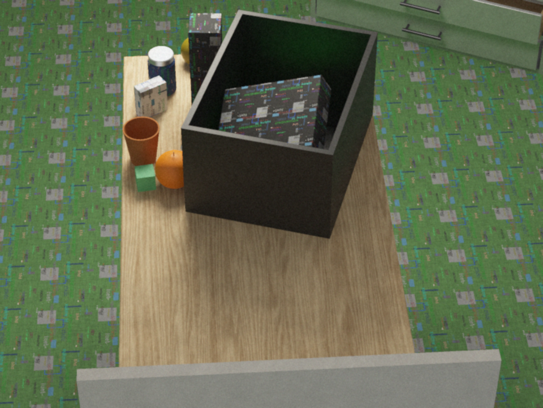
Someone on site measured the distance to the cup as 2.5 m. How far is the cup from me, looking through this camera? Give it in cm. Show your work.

Distance ~ 250.0 cm (from the question)
There's nothing to calculate: the depth is 250.0 cm.
